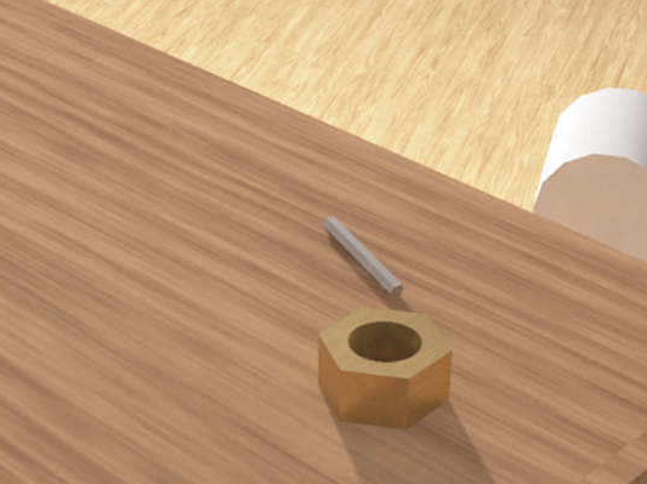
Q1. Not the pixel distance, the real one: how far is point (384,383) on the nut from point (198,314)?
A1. Around 7.8 cm

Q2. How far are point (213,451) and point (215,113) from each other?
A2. Around 19.9 cm

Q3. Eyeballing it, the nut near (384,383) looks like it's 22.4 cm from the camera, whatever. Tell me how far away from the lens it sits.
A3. Around 48.6 cm

